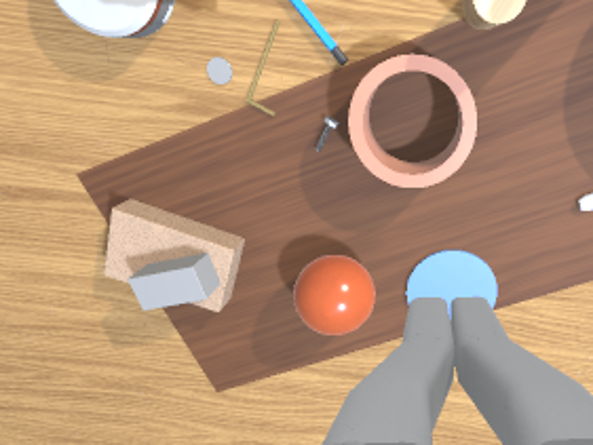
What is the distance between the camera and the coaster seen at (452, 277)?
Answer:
44.1 centimetres
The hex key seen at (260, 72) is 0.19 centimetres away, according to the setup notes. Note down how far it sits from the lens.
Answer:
About 43.1 centimetres, going by the photo. Is 0.19 centimetres a typo?
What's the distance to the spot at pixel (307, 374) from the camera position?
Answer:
52.2 centimetres
